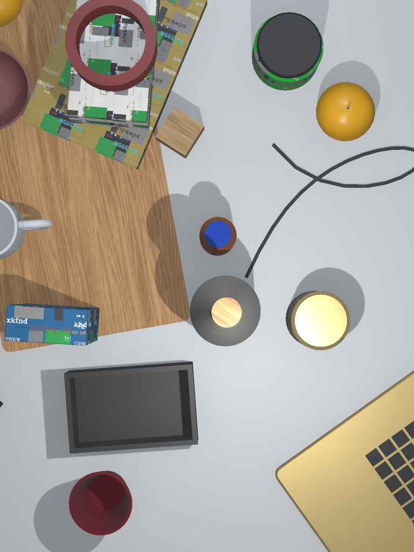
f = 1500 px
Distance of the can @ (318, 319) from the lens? 5.5 ft
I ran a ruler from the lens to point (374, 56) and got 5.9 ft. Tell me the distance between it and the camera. 5.9 ft
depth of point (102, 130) 5.8 ft
